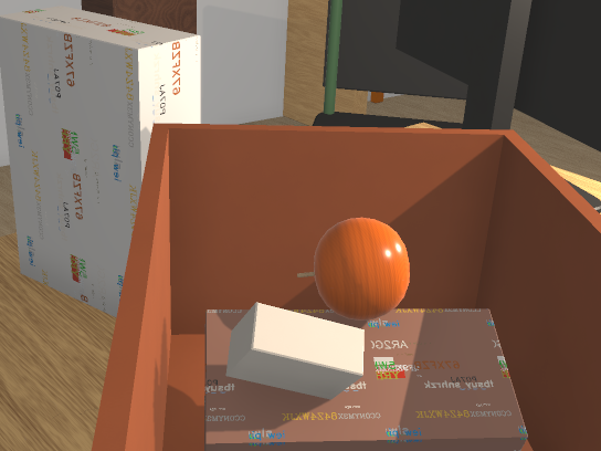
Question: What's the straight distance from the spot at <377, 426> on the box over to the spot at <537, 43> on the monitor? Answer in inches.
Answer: 21.4

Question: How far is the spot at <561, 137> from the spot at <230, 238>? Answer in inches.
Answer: 122.9

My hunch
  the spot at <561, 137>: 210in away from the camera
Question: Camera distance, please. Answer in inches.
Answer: 137.2

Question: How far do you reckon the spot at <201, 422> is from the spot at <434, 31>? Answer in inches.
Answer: 26

